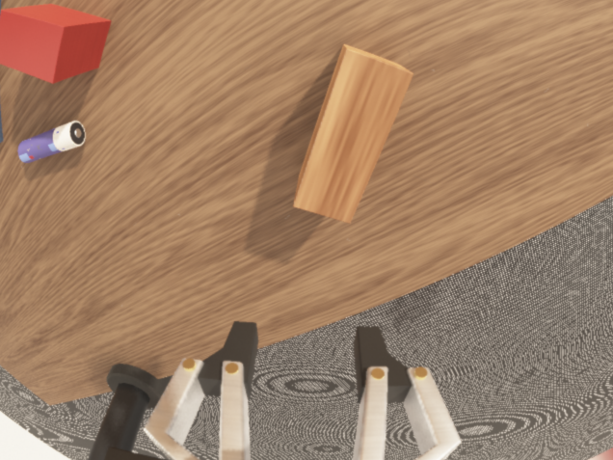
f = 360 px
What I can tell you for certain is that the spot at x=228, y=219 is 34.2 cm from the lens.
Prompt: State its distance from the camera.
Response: 34.2 cm

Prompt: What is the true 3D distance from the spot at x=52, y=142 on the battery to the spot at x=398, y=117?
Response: Approximately 31.9 cm

